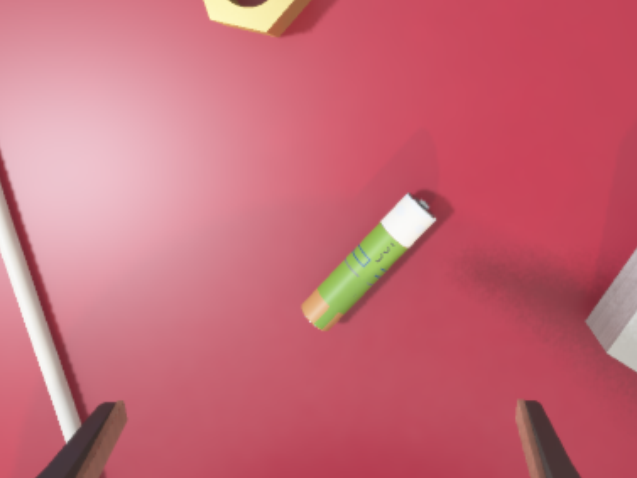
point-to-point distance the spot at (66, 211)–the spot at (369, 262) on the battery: 90 millimeters
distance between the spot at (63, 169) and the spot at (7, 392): 71 millimeters
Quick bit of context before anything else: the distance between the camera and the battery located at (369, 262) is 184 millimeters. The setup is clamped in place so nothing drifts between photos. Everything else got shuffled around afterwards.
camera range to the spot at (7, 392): 222 millimeters
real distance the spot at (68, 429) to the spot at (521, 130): 157 millimeters
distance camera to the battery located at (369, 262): 184 millimeters
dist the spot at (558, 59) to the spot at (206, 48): 96 millimeters
